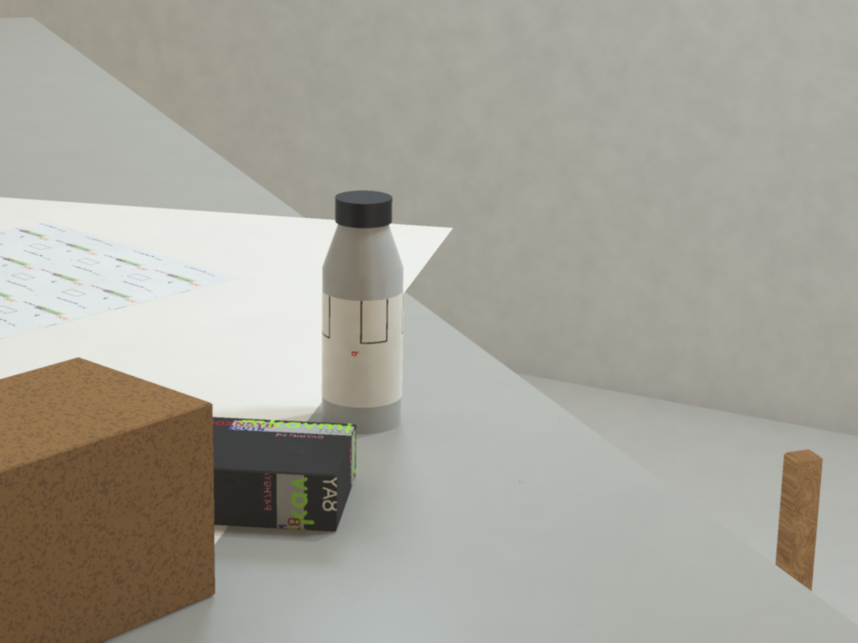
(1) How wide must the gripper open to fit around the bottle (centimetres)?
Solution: 4.2
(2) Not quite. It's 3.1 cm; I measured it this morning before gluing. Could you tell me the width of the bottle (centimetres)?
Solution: 3.1
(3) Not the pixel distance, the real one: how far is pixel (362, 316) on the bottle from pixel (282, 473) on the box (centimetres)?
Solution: 10.1
